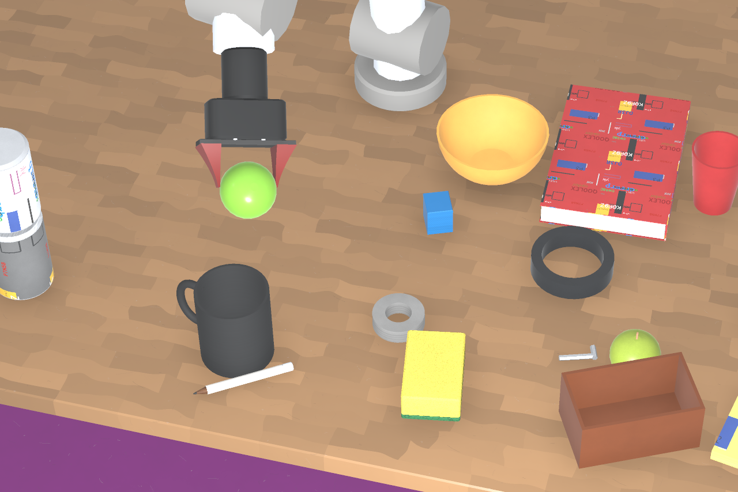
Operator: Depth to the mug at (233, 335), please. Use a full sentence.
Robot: The mug at (233, 335) sits 2.32 m from the camera.
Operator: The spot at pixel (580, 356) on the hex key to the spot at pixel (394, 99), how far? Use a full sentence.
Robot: The straight-line distance between the spot at pixel (580, 356) on the hex key and the spot at pixel (394, 99) is 0.49 m.
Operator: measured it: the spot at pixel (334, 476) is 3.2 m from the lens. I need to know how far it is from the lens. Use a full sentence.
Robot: Seen from the camera, the spot at pixel (334, 476) lies at a depth of 3.2 m.
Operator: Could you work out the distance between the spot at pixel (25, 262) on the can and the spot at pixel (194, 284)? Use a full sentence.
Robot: The vector from the spot at pixel (25, 262) on the can to the spot at pixel (194, 284) has a length of 0.22 m.
